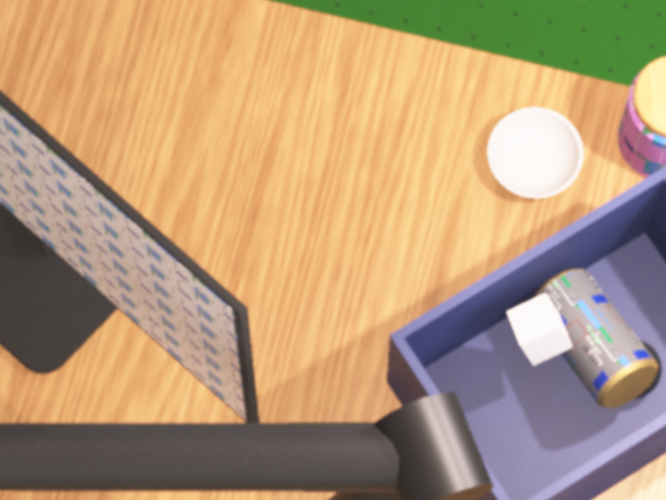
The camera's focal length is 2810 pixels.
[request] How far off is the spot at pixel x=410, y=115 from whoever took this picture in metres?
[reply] 2.8 meters.
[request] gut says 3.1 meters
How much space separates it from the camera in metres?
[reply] 2.8 meters.
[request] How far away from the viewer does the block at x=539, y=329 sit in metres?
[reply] 2.5 meters.
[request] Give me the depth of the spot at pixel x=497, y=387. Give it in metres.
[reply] 2.7 meters.
